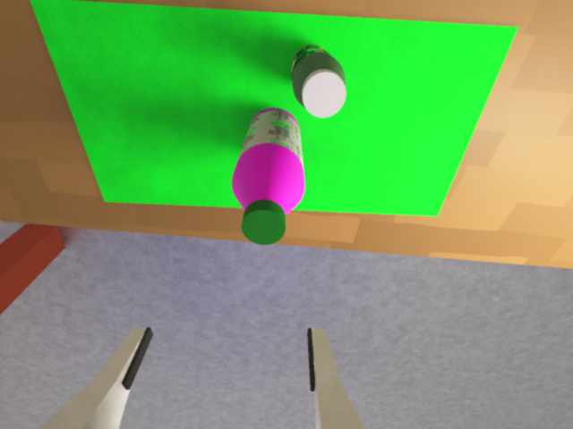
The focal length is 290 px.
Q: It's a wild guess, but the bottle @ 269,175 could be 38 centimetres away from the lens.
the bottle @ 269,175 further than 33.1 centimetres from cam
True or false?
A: False
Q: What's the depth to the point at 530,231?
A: Its depth is about 43.9 centimetres.
